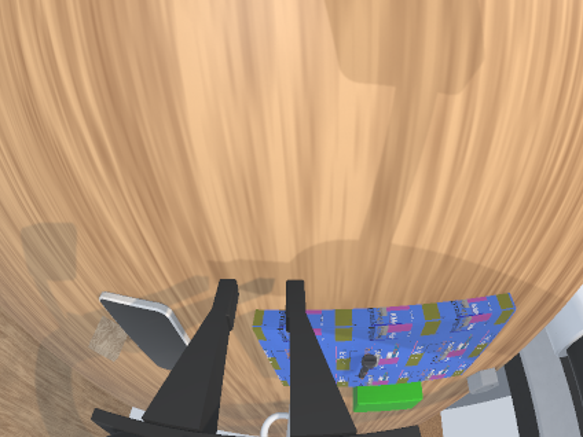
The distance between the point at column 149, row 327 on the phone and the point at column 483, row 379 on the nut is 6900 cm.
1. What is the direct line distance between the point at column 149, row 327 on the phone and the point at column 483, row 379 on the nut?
About 37 cm, going by the photo. Is 6900 cm a typo?
